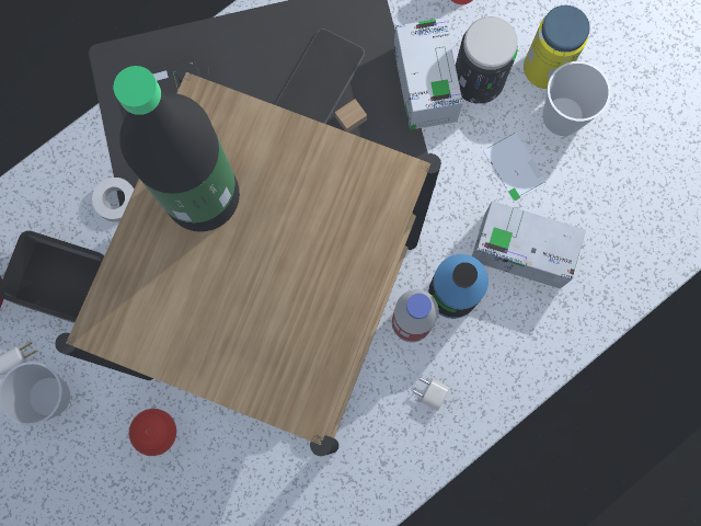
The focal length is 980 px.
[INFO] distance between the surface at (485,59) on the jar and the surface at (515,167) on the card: 183 mm
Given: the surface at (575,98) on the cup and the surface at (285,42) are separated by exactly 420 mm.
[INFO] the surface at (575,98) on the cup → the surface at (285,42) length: 420 mm
